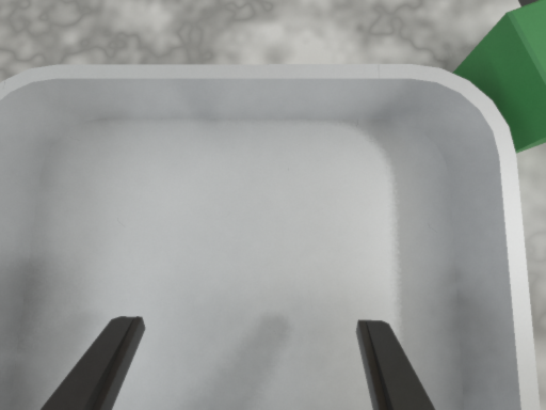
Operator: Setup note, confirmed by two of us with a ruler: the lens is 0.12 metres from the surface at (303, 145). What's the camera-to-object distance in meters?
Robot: 0.12
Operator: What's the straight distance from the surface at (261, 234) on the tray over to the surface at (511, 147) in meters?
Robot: 0.075
